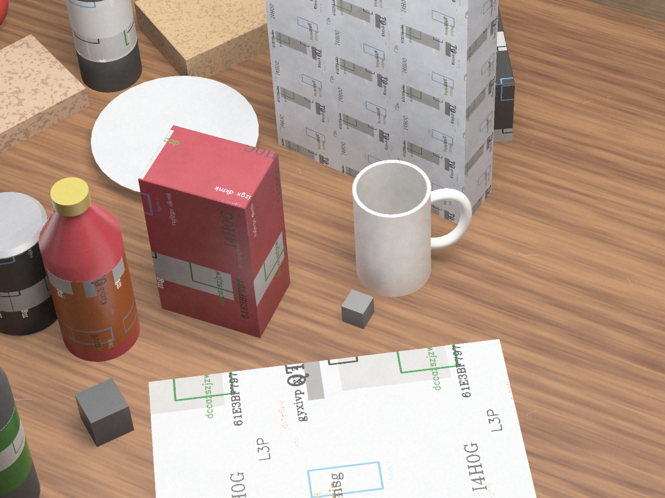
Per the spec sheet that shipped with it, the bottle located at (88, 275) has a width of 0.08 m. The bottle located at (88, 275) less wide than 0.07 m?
No
